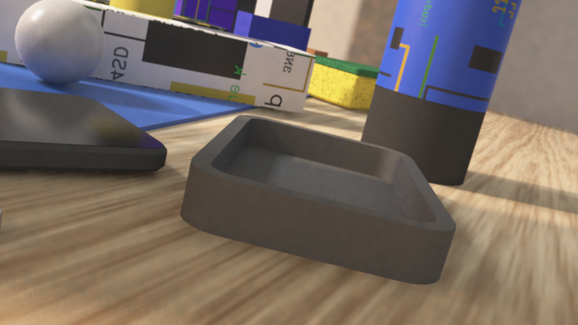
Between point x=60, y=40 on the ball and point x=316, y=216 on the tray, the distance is 7.2 inches.
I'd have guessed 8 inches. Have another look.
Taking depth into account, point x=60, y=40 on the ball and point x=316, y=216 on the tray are 7.2 inches apart.
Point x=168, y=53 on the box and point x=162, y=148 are 6.9 inches apart.
